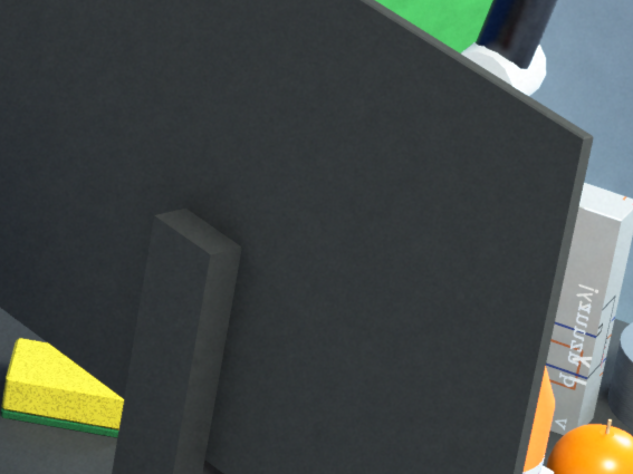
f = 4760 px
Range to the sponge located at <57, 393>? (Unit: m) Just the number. 3.22
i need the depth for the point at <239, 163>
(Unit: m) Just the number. 2.88
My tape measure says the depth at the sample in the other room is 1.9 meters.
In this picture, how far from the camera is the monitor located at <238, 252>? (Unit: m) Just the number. 2.9
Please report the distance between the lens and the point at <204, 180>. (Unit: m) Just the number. 2.91
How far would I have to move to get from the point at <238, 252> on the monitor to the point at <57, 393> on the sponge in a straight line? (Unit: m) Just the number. 0.36
